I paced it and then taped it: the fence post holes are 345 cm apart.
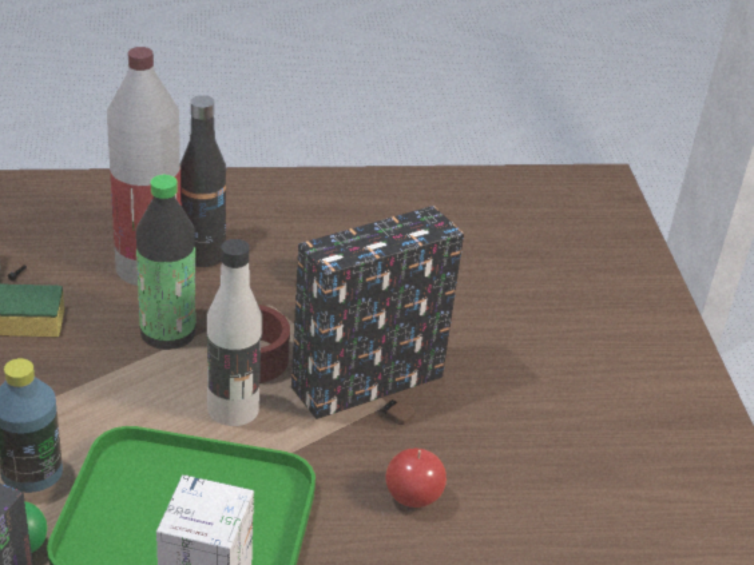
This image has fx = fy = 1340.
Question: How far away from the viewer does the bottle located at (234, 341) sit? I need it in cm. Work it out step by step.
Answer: Real size: about 5.7 cm
Edge pixels: (207, 332), (260, 332)
Size in the image = 260 - 207 = 53 px
Distance = focal length * real size / size in the image = 1340 * 5.7 / 53 = 144.1 cm
